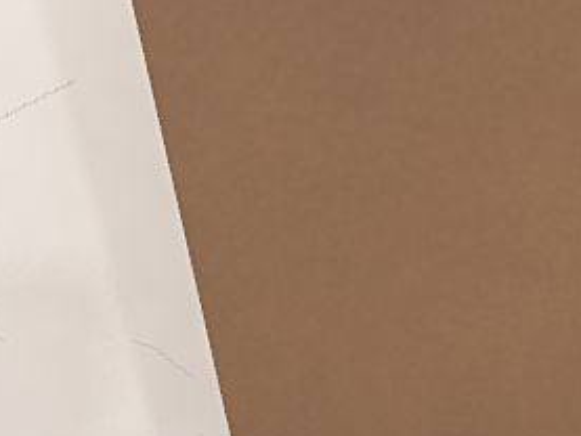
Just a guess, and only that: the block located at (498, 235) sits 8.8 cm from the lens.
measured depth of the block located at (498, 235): 7.2 cm
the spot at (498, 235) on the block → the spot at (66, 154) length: 6.1 cm
